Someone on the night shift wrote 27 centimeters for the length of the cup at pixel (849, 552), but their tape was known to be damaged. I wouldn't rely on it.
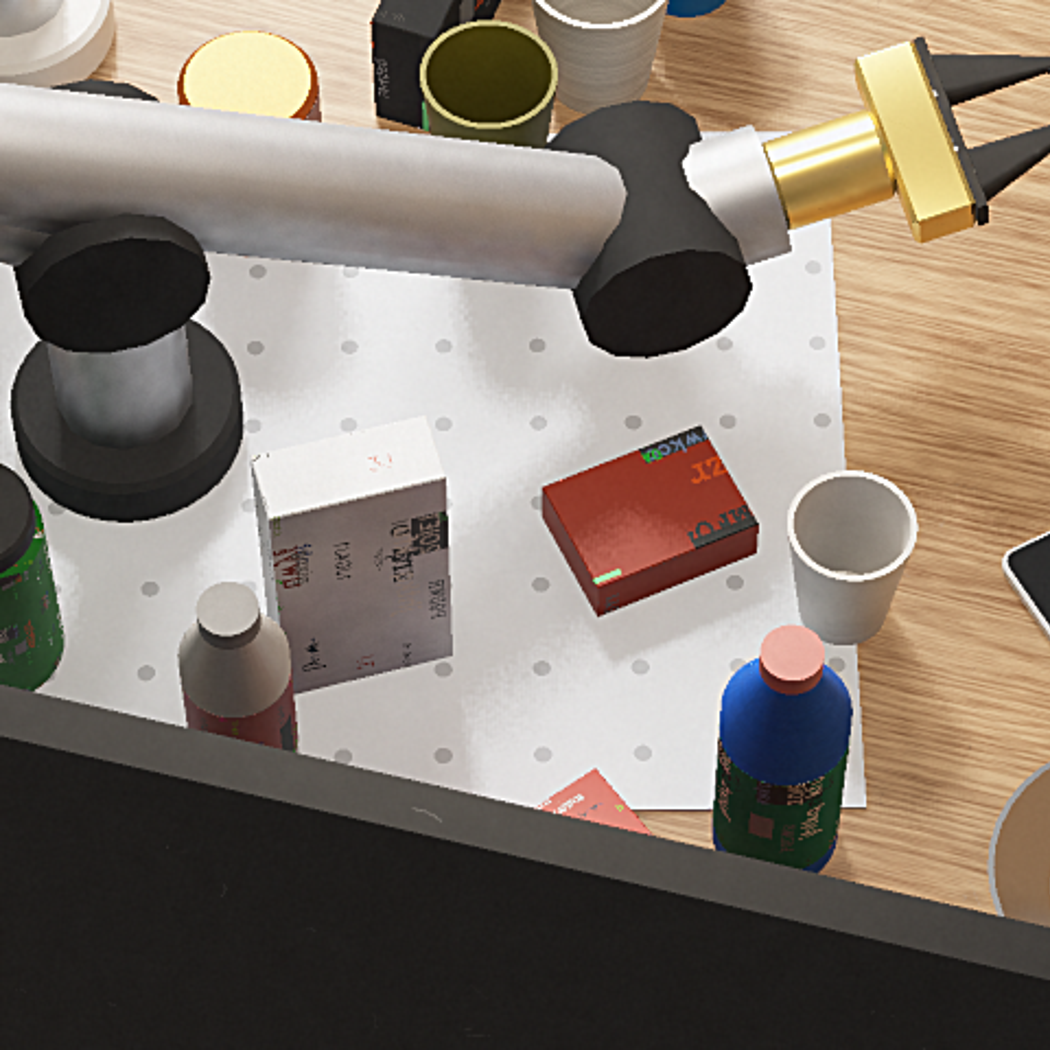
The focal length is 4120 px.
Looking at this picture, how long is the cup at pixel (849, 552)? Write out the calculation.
Depth ≈ 208.9 cm
Edges: (852, 471), (852, 644)
Size in pixels = 644 - 471 = 173 px
Actual size = depth · size in pixels / focal length = 208.9 · 173 / 4120 = 8.8 cm
